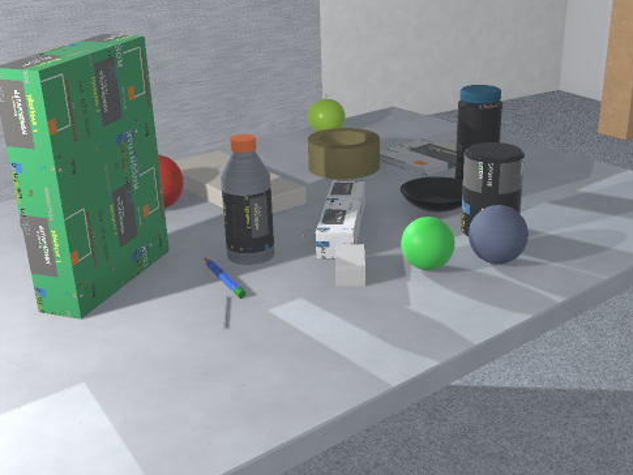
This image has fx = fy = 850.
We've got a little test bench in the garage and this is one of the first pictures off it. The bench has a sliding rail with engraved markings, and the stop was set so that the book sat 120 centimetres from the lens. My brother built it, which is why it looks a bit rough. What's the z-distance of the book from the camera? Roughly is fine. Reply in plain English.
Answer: Measured from the camera, the book is 120 centimetres away.
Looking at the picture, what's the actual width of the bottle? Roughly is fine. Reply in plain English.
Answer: The physical width of the bottle comes out to 5 centimetres.
